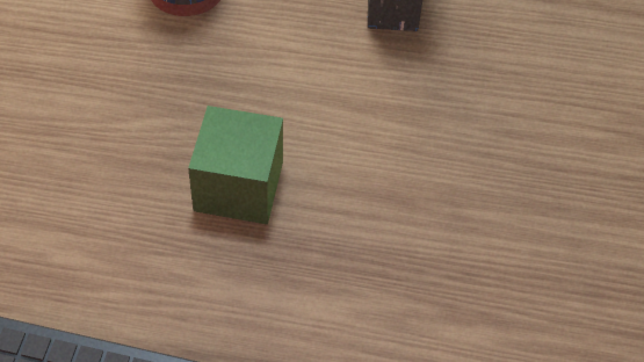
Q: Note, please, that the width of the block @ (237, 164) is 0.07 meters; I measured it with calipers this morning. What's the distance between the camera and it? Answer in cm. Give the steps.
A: Real span ≈ 7.0 cm (from the question)
Edges: (191, 156), (279, 172)
Span in pixels = sqrt((279 - 191)^2 + (172 - 156)^2) = 89 px
Focal length ≈ 1100 px
Distance from the camera = focal length * real span / span in pixels = 1100 * 7.0 / 89 = 86.5 cm
